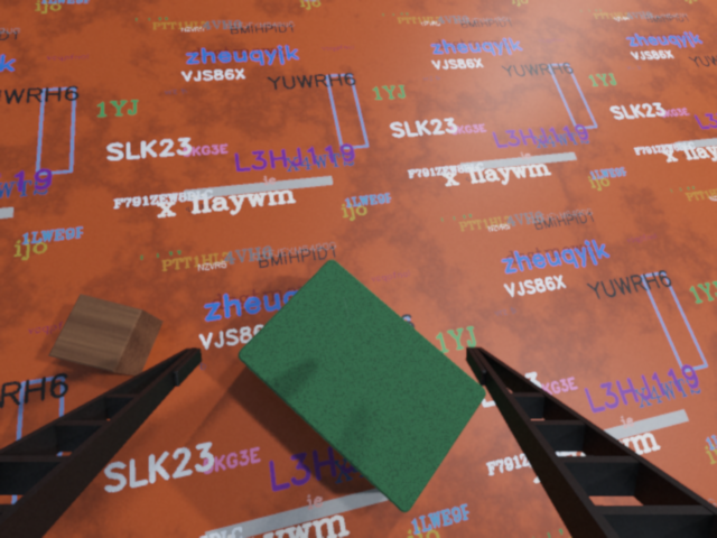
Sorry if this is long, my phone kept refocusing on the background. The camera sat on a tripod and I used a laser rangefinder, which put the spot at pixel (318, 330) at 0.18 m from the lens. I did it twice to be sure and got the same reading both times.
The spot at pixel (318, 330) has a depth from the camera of 0.18 m.
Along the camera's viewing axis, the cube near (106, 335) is 0.18 m out.
